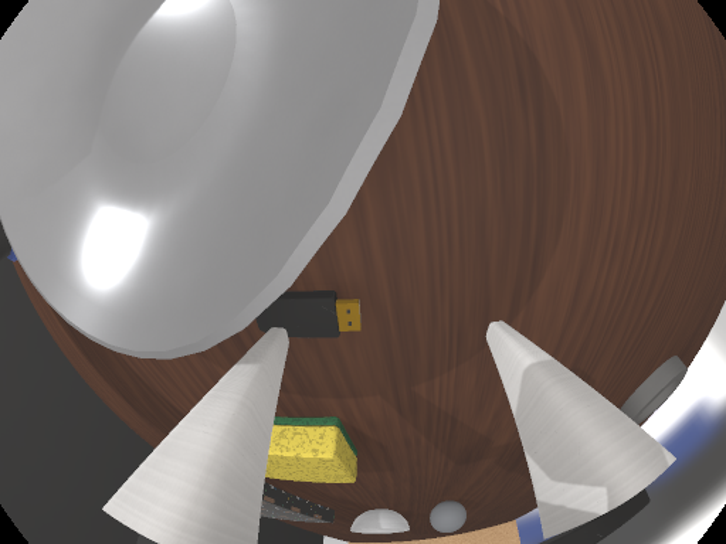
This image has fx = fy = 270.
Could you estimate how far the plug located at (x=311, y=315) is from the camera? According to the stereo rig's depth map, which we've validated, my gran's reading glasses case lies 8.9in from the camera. Around 4in
